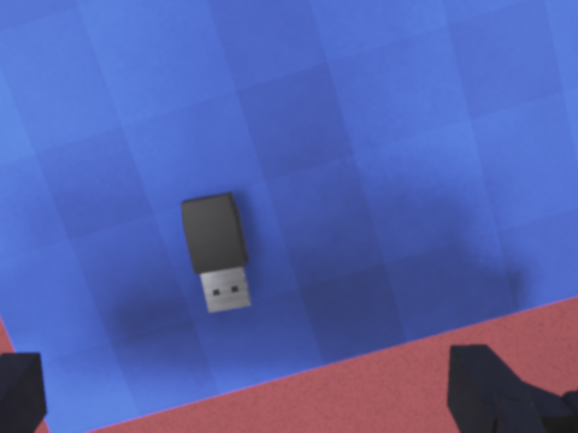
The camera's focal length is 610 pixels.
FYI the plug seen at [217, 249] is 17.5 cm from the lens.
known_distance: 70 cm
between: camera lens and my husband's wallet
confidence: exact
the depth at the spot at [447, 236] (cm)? Along the camera's viewing axis, the spot at [447, 236] is 18.1 cm out.
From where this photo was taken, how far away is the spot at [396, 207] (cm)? The spot at [396, 207] sits 17.9 cm from the camera.
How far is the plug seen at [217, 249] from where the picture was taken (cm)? The distance from the camera to the plug seen at [217, 249] is 17.5 cm.
